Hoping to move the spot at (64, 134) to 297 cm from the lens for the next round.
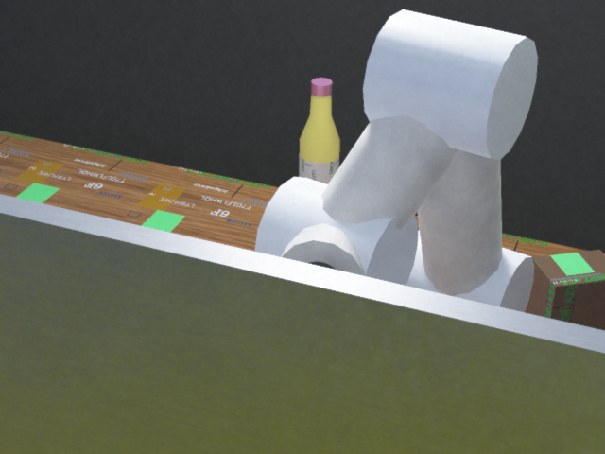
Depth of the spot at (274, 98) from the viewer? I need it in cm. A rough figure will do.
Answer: The camera is 199 cm from the spot at (274, 98).
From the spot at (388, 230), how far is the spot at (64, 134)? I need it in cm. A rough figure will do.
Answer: Roughly 146 cm.
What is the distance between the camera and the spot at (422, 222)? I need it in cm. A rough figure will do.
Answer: Around 101 cm.
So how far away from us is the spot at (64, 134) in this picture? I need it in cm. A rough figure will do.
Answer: Estimated at 223 cm.
